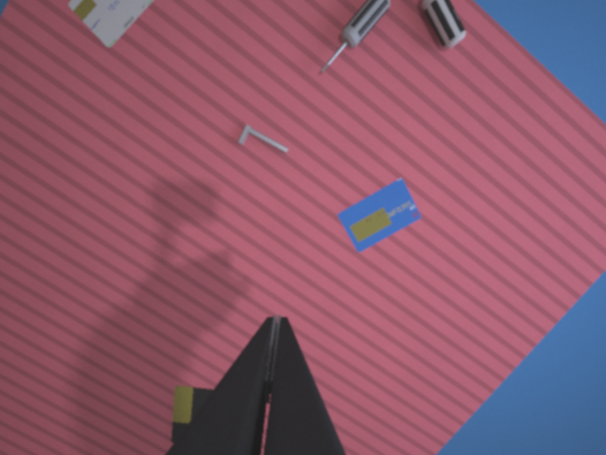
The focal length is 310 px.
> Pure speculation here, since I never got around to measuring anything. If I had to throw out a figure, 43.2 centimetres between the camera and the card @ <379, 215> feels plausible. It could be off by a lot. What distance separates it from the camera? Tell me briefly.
Depth: 36.7 centimetres.
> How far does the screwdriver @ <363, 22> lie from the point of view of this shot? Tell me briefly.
Around 32.3 centimetres.
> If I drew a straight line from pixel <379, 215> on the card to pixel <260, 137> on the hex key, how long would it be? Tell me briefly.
Estimated: 16.1 centimetres.
